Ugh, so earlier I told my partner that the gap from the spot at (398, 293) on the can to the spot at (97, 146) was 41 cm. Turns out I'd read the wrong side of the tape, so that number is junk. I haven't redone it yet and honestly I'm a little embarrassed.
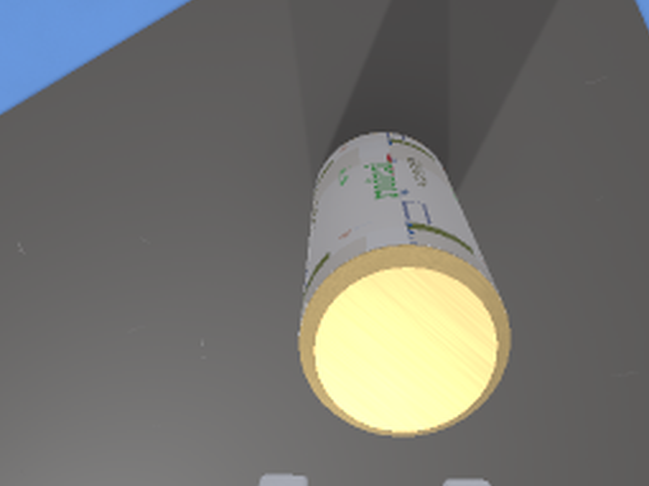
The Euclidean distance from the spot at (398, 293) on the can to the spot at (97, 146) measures 17 cm.
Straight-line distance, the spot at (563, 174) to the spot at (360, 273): 16 cm.
